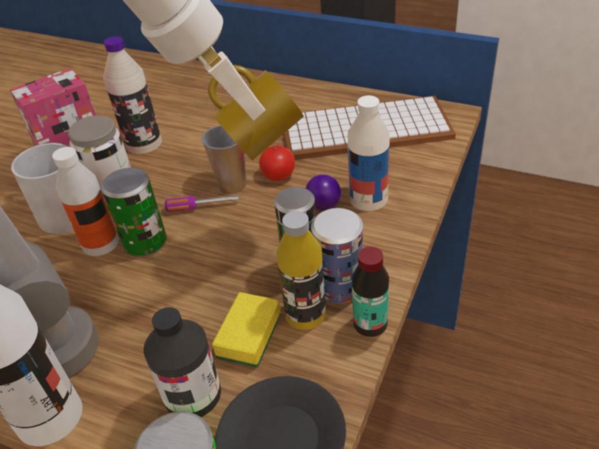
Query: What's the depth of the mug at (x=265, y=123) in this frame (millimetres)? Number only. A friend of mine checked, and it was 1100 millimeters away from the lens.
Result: 1100
